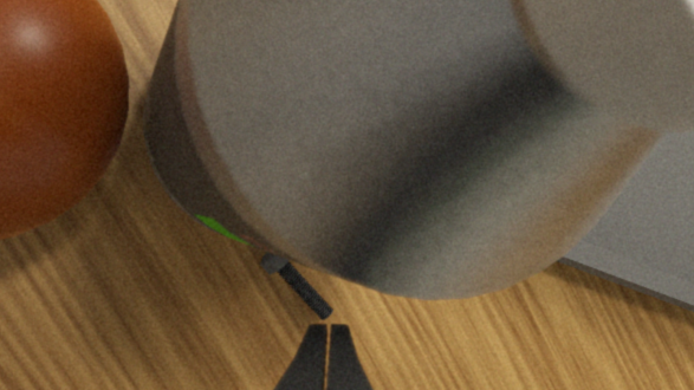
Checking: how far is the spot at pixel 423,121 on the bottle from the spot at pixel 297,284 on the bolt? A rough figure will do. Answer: approximately 14 cm
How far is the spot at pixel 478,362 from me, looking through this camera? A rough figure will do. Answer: approximately 22 cm
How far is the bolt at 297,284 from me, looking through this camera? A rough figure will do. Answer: approximately 19 cm
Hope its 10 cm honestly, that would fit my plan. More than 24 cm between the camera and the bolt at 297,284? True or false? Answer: false
